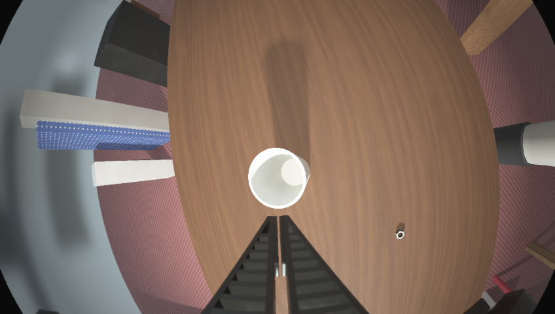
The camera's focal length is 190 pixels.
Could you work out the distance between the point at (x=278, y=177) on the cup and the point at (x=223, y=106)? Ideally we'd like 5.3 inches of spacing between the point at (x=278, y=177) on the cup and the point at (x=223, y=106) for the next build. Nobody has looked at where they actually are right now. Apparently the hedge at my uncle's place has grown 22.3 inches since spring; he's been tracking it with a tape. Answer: 7 inches
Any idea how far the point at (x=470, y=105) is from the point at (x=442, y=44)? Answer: 4.7 inches
